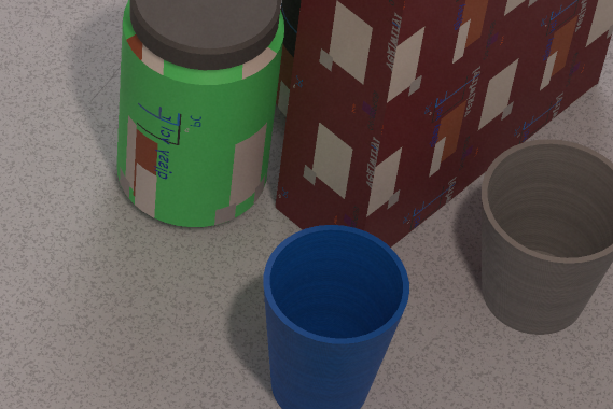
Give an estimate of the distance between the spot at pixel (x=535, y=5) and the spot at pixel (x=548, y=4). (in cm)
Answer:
Approx. 1.4 cm.
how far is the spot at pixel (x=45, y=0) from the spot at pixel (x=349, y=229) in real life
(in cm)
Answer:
Approx. 27.3 cm.
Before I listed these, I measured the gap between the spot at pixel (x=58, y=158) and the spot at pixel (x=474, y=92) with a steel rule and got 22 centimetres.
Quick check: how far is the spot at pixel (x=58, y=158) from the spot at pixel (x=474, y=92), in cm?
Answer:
22 cm.
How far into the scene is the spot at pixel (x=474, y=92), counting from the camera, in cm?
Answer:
Approx. 112.9 cm.
